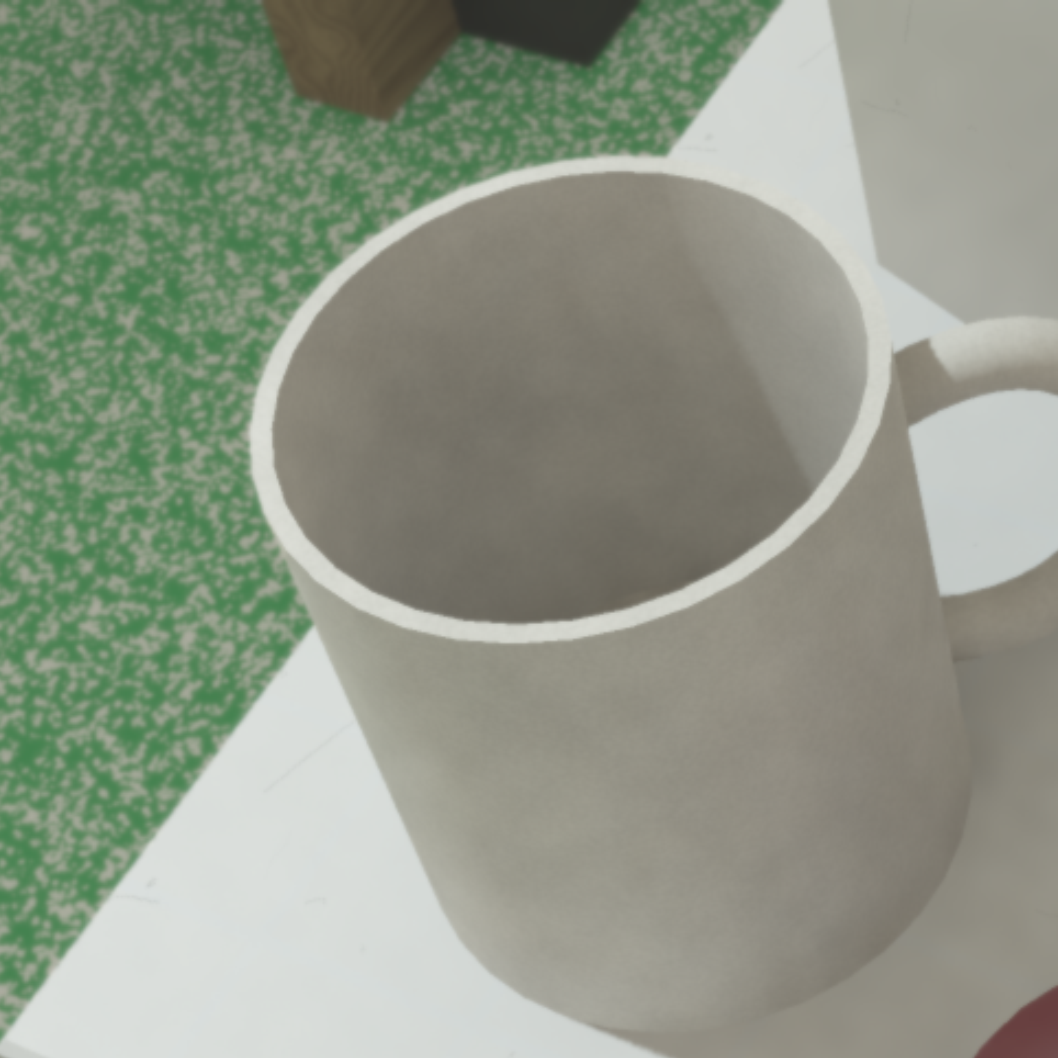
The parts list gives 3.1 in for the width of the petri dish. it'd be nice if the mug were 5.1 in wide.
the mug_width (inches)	4.6
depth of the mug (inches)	19.6
